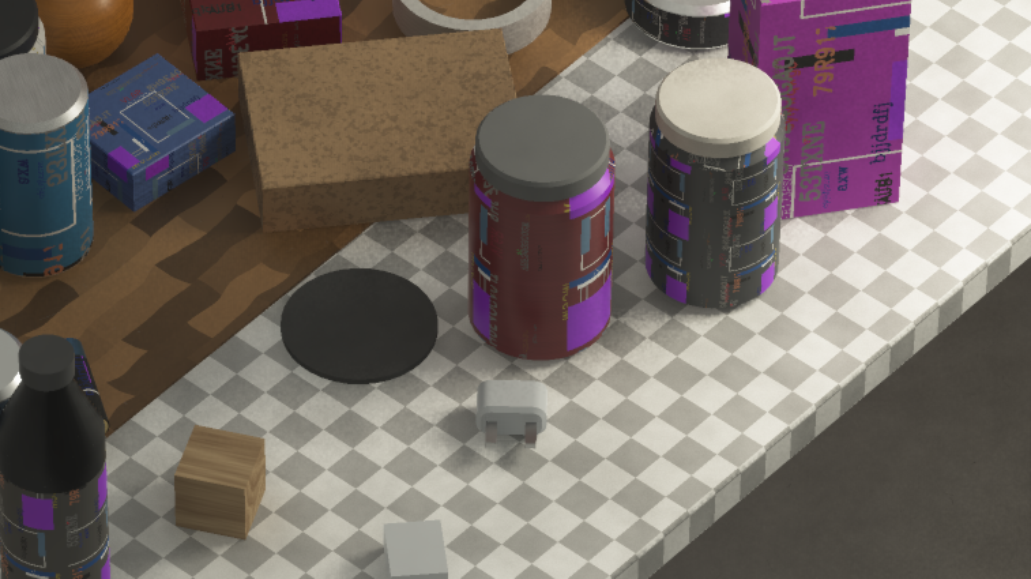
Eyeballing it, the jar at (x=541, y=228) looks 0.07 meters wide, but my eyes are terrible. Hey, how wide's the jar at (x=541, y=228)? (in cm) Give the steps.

Distance ≈ 428.8 cm
Edge pixels: (468, 226), (611, 228)
Apparent span = √((611 − 468)² + (228 − 226)²) = 143 px
Focal length ≈ 7680 px
Physical span = distance × apparent span / focal length = 428.8 × 143 / 7680 = 8.0 cm
